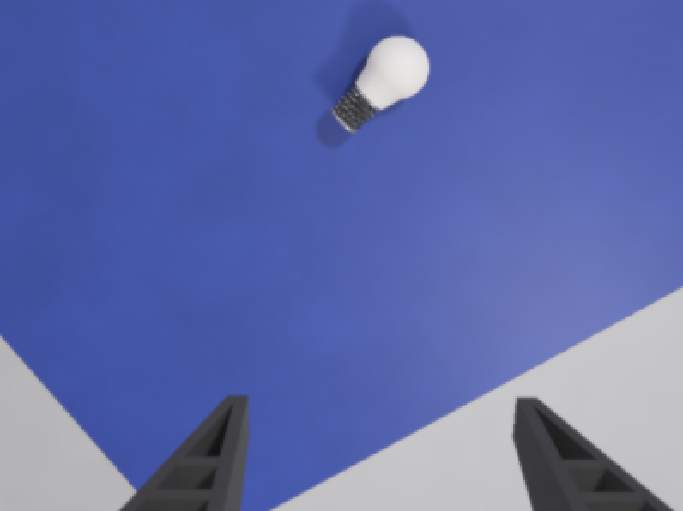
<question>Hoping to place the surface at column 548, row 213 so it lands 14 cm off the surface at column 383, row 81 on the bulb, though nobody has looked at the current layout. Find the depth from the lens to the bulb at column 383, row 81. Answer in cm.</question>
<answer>39.8 cm</answer>
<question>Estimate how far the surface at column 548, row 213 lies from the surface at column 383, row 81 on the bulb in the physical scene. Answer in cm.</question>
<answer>11.5 cm</answer>
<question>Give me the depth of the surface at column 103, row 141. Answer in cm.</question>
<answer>43.2 cm</answer>
